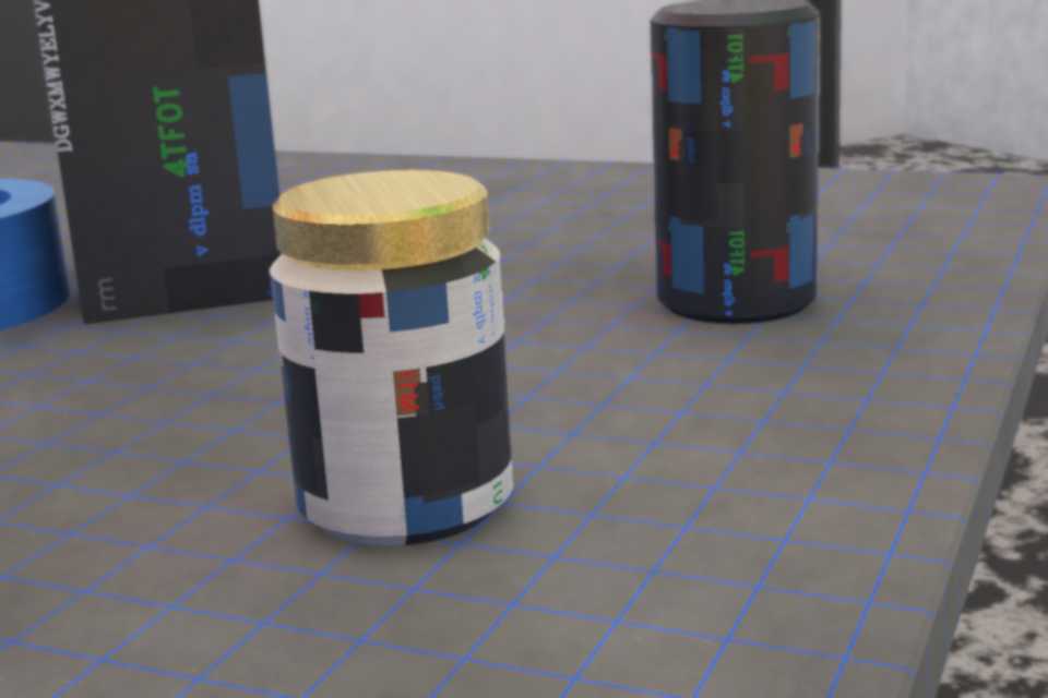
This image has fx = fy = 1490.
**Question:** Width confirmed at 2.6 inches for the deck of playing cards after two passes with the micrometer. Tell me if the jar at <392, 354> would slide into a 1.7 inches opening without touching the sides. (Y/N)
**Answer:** N

